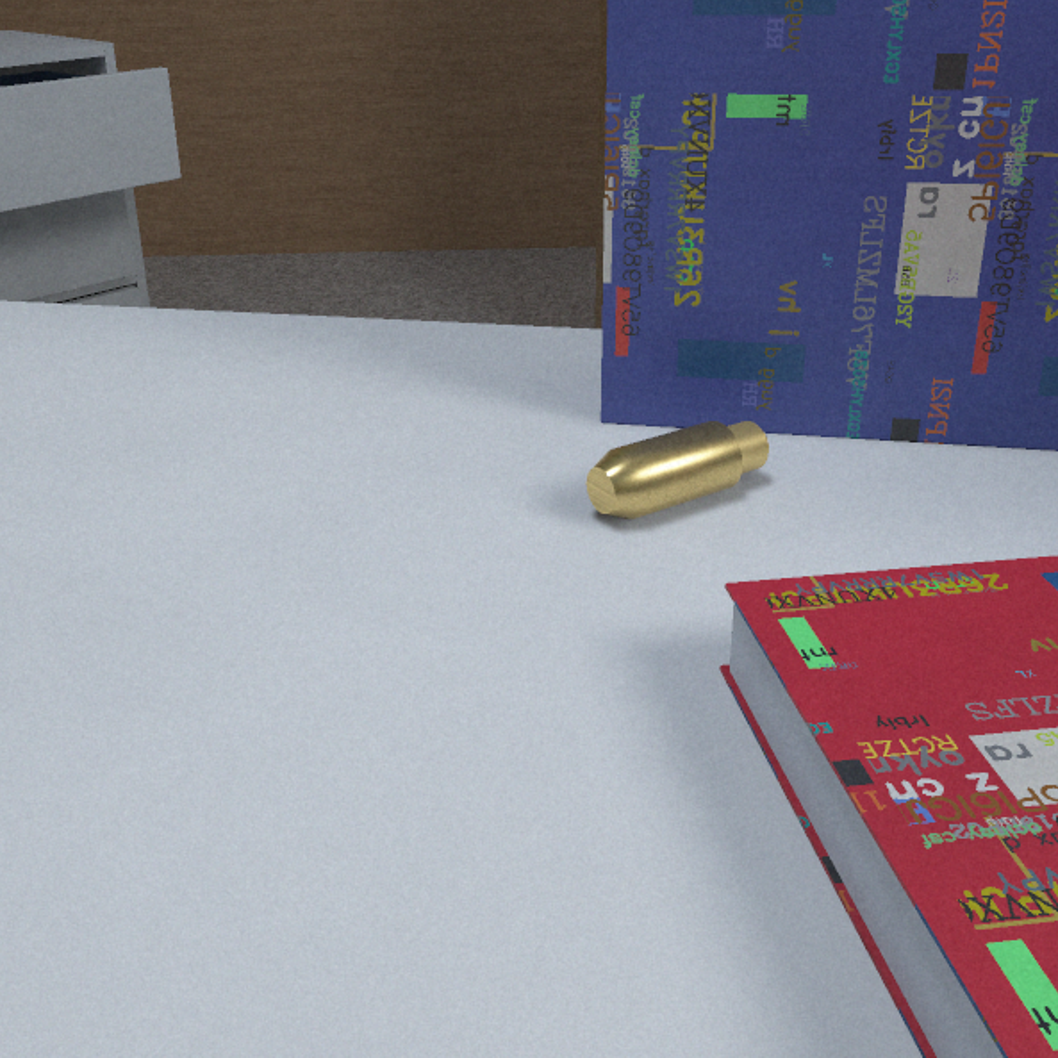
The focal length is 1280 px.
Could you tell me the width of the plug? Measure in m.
around 0.018 metres

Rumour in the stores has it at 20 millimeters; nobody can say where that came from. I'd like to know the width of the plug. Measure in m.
around 0.018 metres

